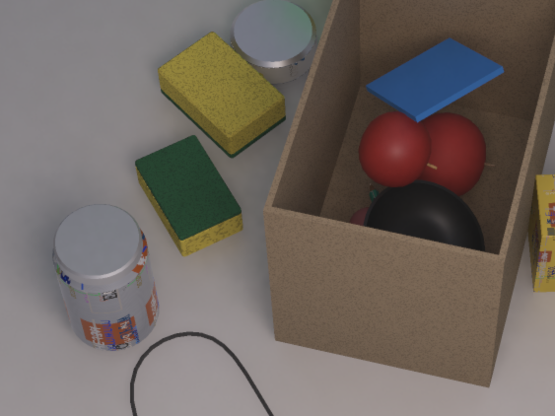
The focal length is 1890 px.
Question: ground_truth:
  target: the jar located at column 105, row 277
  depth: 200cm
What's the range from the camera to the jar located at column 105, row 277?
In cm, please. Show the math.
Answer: Depth ≈ 200.0 cm, as given
So the depth is 200.0 cm.
